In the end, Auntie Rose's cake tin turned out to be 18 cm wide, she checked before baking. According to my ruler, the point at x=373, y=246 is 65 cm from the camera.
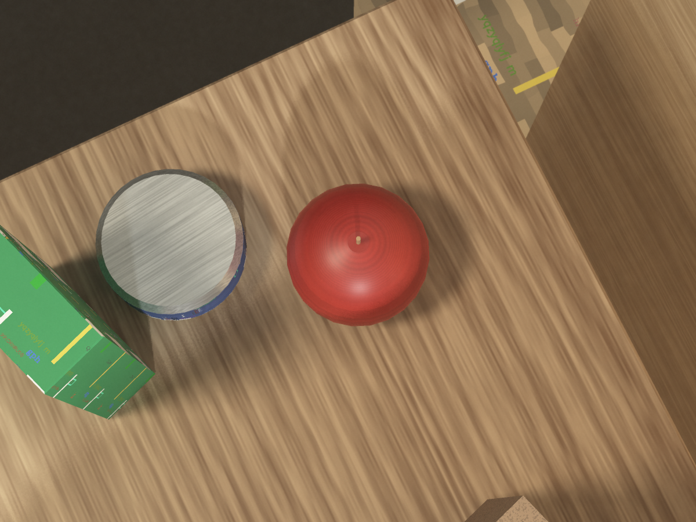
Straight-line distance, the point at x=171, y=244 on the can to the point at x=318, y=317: 8 cm.
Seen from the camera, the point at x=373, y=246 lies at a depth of 65 cm.
